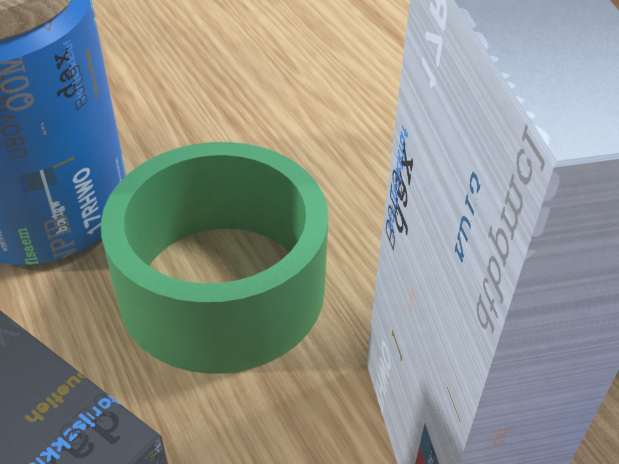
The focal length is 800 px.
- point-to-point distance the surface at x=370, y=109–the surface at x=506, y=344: 294 millimetres
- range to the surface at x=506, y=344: 189 millimetres
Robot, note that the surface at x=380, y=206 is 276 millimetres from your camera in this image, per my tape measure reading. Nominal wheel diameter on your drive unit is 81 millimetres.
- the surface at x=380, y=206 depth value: 276 millimetres
